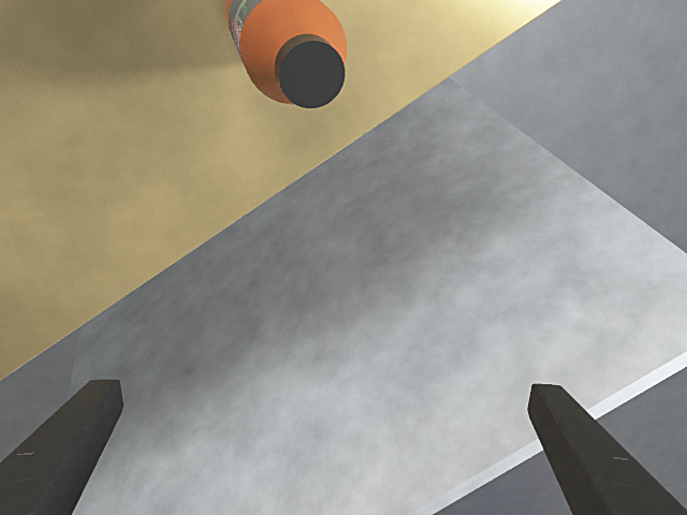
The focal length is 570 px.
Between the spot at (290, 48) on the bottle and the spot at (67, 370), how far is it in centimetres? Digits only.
117.6
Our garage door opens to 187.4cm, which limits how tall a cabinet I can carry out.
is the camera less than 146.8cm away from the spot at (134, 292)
Yes.
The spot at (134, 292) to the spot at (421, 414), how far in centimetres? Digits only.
64.9
